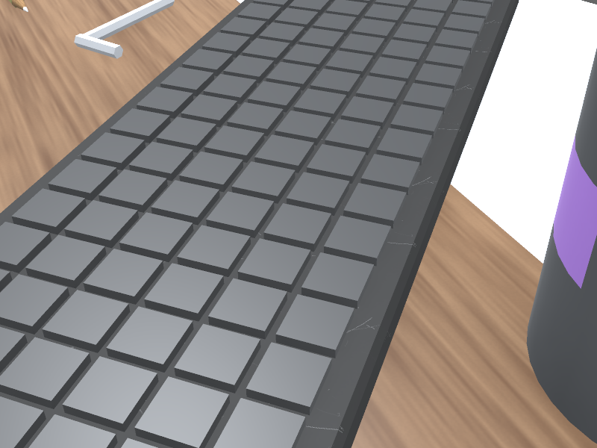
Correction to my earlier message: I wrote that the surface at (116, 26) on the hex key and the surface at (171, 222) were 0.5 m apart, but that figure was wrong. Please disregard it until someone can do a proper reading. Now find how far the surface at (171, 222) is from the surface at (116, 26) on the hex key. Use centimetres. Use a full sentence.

A straight line from the surface at (116, 26) on the hex key to the surface at (171, 222) would be 19 cm long.

